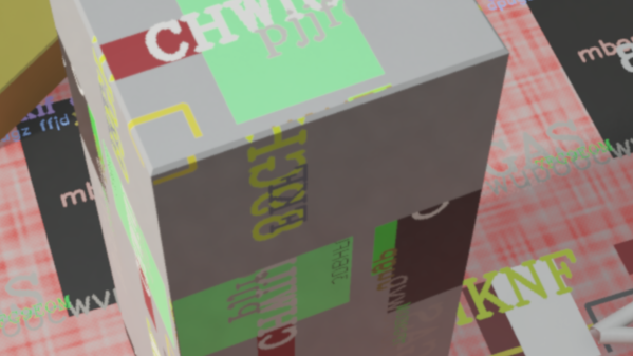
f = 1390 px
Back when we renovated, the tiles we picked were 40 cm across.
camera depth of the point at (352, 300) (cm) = 30
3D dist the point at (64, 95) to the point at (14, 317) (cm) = 9
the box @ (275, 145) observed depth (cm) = 24
